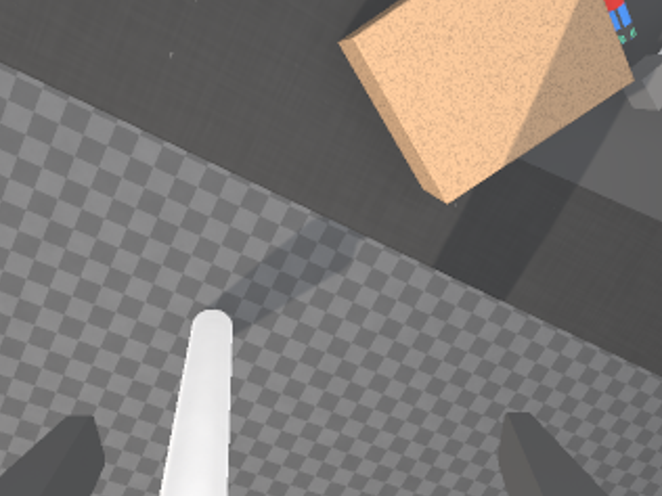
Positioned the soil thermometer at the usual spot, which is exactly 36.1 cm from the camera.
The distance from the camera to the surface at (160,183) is 112.6 cm.
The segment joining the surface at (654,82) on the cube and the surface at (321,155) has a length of 26.5 cm.
